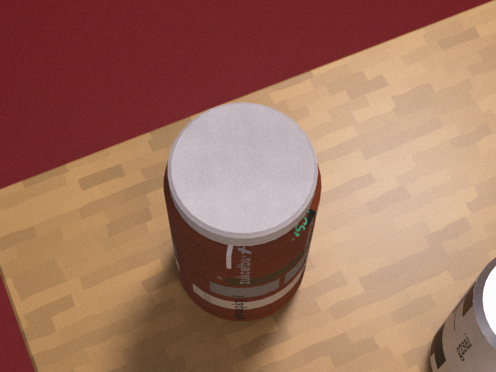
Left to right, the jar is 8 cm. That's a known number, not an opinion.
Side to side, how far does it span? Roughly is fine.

8 cm

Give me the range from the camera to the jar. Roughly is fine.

45 cm

